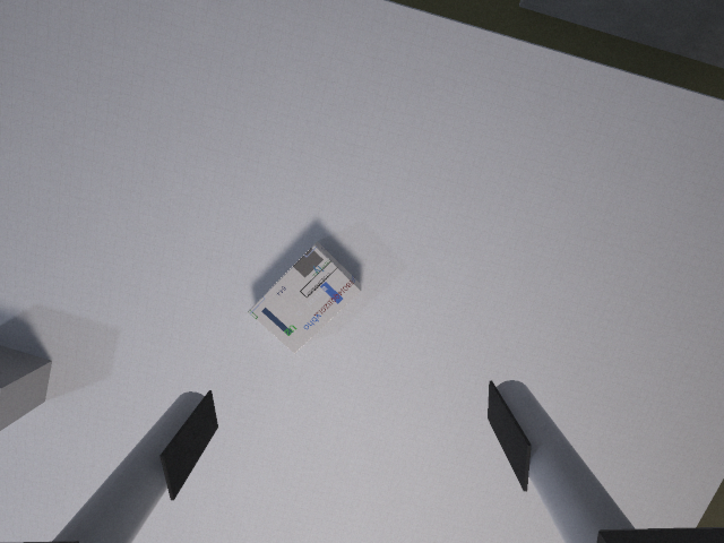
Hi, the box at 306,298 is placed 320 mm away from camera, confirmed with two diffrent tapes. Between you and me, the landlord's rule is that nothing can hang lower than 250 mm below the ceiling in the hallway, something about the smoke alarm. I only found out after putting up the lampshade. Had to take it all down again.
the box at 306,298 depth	320 mm
